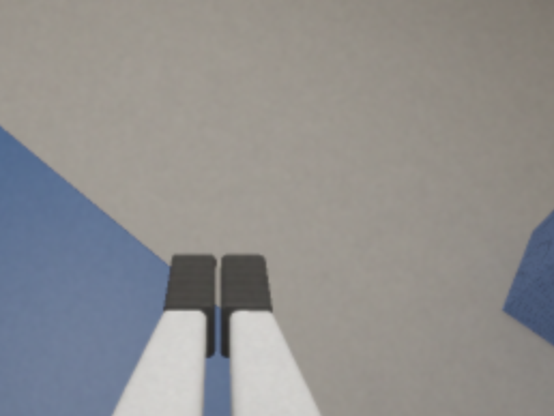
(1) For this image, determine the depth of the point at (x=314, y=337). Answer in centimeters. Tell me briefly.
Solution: Maybe 113.3 centimeters.
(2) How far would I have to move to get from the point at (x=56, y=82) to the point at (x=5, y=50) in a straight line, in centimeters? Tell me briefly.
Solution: Close to 15.8 centimeters.
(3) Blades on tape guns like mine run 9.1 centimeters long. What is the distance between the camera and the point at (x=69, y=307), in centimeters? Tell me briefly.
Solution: About 30 centimeters.
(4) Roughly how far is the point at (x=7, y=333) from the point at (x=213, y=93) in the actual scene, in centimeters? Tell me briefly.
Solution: About 119.2 centimeters.
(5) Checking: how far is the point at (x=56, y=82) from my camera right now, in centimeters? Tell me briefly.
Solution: 130.2 centimeters or so.
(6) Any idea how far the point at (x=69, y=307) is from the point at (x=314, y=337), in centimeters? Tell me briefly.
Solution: My estimate is 86.4 centimeters.
